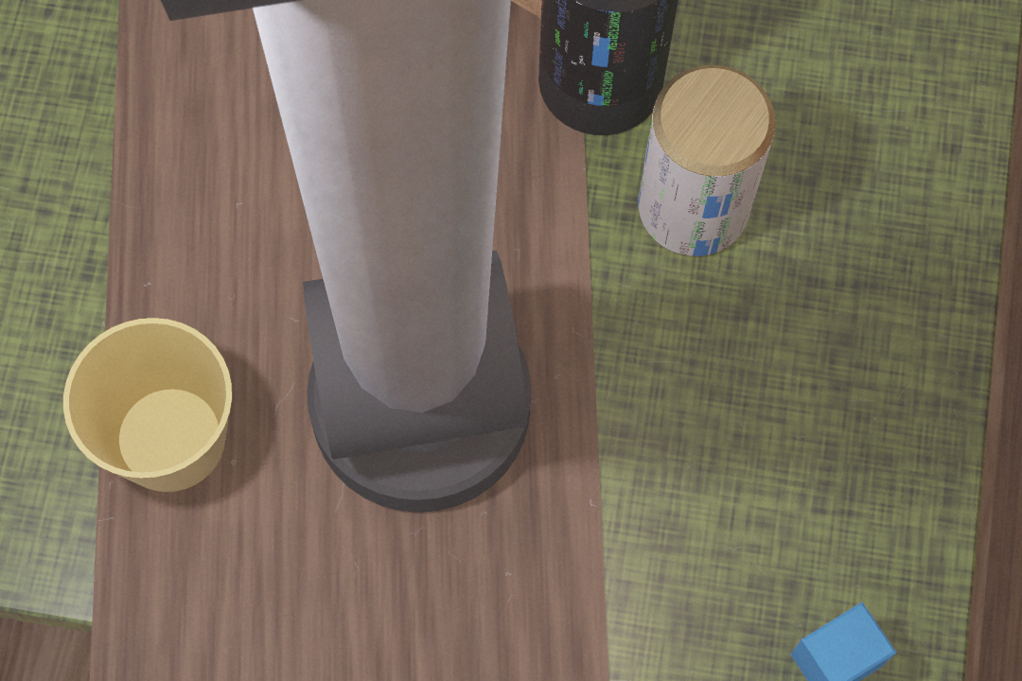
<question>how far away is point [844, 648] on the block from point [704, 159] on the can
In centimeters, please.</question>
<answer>Point [704, 159] on the can and point [844, 648] on the block are 26.8 cm apart.</answer>
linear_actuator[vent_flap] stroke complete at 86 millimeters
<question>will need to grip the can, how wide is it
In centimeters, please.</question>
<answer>Measured across, the can comes to 6.4 cm.</answer>
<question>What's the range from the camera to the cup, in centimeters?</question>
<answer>Relative to the camera, the cup sits at a depth of 111.5 cm.</answer>
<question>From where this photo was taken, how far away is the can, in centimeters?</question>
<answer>The z-distance from the camera to the can is 104.2 cm.</answer>
